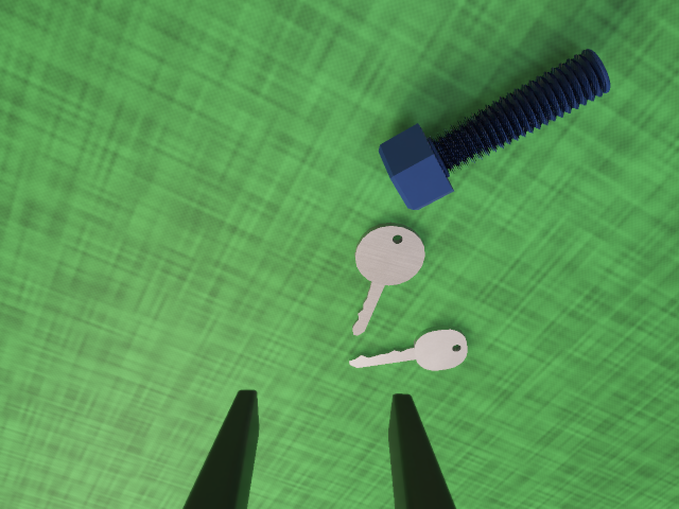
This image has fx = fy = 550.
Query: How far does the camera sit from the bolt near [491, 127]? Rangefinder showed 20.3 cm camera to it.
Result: It's 20.3 cm.
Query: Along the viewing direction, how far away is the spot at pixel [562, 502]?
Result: The camera is 35.3 cm from the spot at pixel [562, 502].
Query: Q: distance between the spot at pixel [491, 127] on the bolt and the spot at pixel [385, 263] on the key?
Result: It comes to 8 cm.
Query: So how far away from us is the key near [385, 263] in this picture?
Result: The camera is 25.3 cm from the key near [385, 263].
